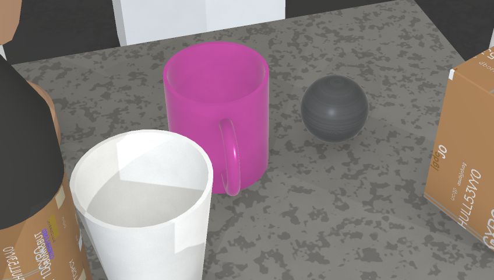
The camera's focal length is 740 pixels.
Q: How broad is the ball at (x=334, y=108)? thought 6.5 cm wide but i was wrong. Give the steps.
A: Depth: about 61.2 cm
Edges: (300, 109), (369, 109)
Apparent size = 369 - 300 = 69 px
Physical size = depth * apparent size / focal length = 61.2 * 69 / 740 = 5.7 cm
